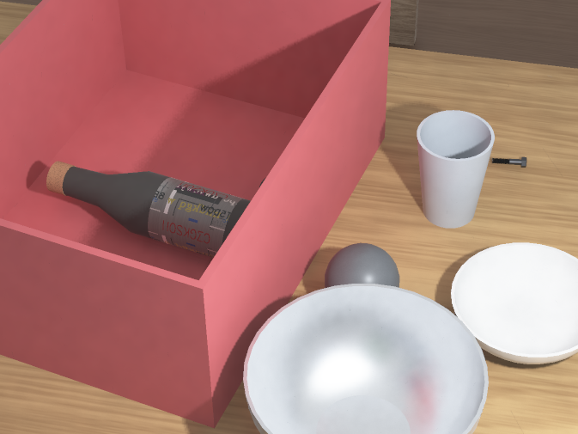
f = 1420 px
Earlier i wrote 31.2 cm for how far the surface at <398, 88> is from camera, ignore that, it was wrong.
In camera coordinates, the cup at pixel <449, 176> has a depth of 128.9 cm.
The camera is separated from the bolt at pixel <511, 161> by 140.3 cm.
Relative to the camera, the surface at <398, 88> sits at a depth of 149.7 cm.
